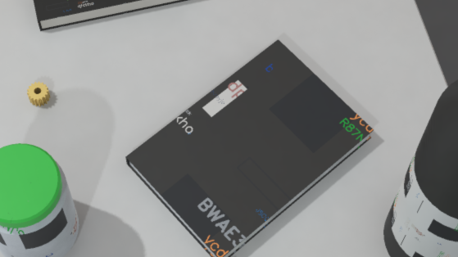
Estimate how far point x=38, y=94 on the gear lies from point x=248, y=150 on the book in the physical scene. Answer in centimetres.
Around 21.2cm.
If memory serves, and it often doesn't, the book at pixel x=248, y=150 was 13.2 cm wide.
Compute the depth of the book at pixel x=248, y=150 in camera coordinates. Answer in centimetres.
Around 94cm.
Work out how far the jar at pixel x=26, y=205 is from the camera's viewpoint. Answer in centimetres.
Around 81.2cm.
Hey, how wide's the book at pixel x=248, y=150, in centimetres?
Around 13.5cm.
